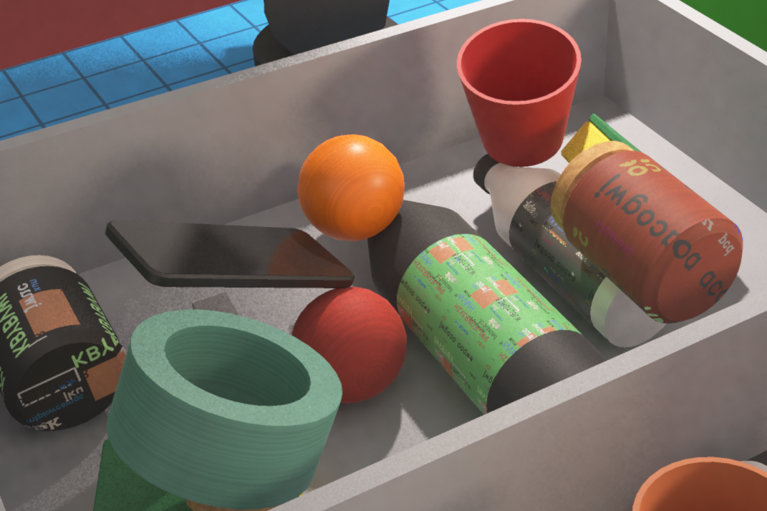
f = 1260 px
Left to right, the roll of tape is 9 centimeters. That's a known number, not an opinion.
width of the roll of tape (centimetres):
9
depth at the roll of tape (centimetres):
50
